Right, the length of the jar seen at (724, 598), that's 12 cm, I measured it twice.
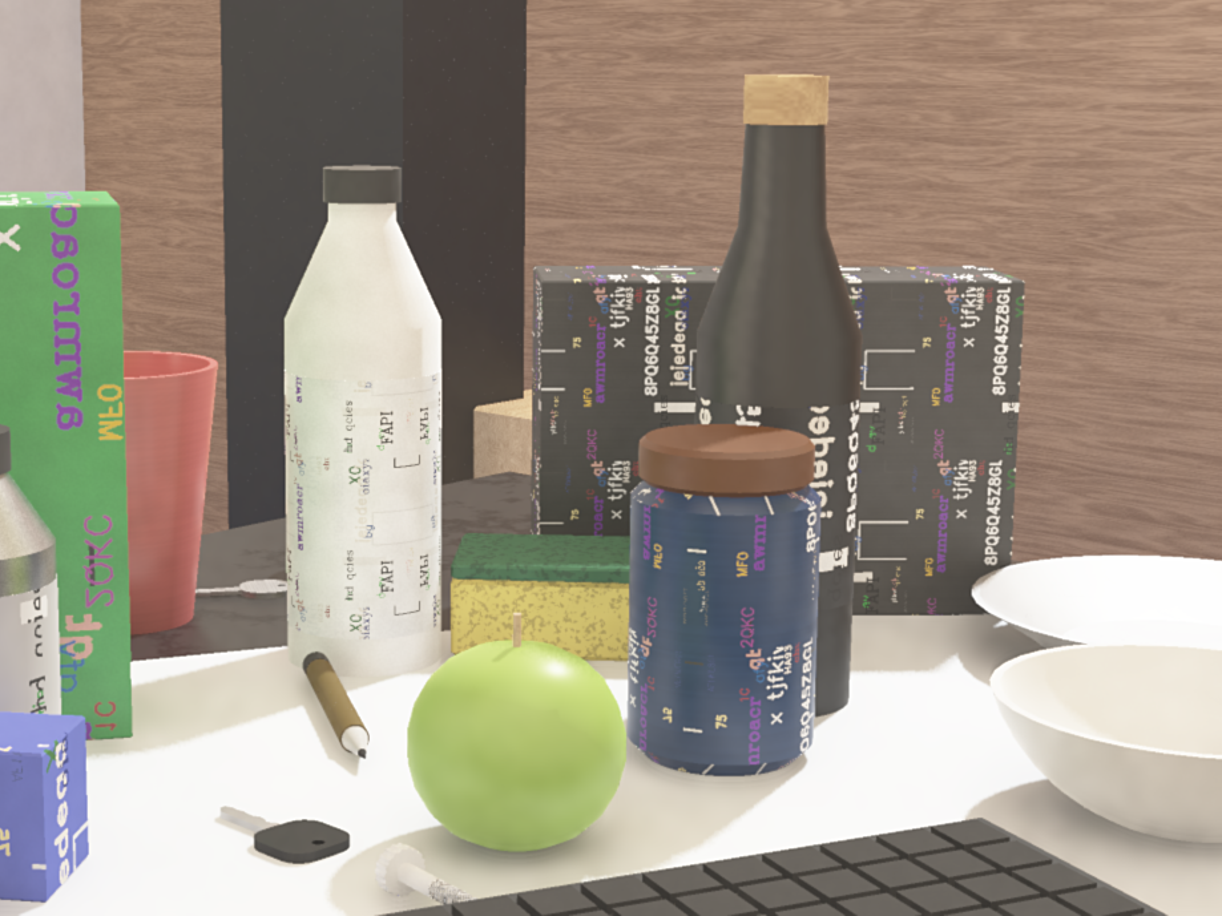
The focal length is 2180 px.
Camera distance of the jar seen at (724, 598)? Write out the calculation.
Physical span = 12.0 cm (your figure)
Opposite edges: (720, 775), (727, 425)
Span in pixels = √((727 - 720)² + (775 - 425)²) = 350 px
Depth = focal length × physical span / span in pixels = 2180 × 12.0 / 350 = 74.7 cm
